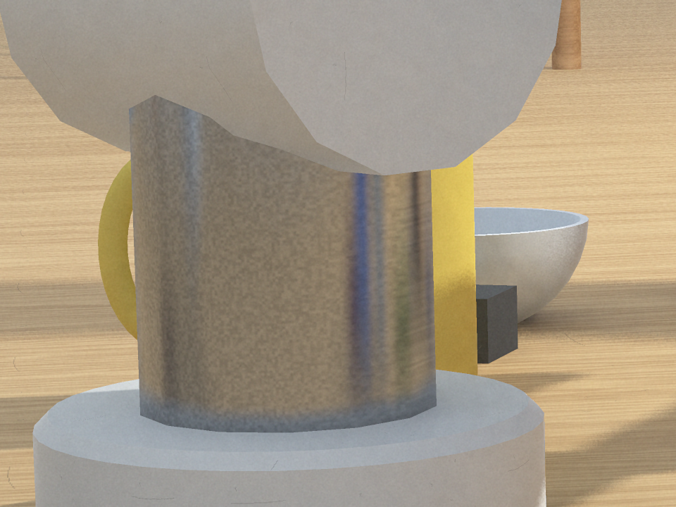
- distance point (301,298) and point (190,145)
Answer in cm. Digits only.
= 4.8
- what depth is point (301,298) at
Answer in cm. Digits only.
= 72.2
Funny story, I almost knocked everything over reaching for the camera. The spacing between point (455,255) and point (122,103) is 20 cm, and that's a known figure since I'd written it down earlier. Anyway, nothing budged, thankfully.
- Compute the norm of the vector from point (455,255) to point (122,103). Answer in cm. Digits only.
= 20
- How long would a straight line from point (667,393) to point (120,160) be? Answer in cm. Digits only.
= 91.4
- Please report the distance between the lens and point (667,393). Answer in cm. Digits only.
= 92.1
